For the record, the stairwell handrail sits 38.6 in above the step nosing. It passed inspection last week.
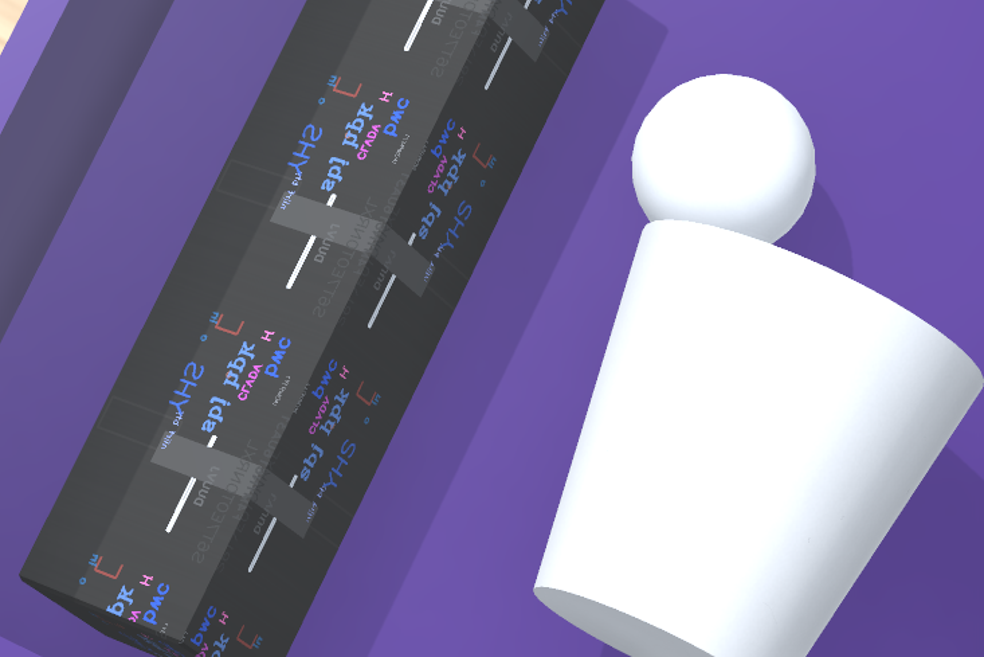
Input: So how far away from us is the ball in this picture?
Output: about 37.2 in
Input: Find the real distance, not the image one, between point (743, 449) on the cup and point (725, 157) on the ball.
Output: about 3 in
